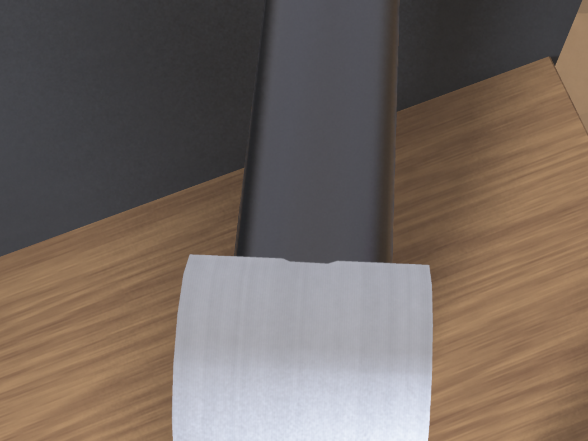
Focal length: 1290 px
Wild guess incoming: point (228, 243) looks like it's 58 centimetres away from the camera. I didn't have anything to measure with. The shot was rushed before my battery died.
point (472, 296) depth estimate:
106 centimetres
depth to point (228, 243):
108 centimetres
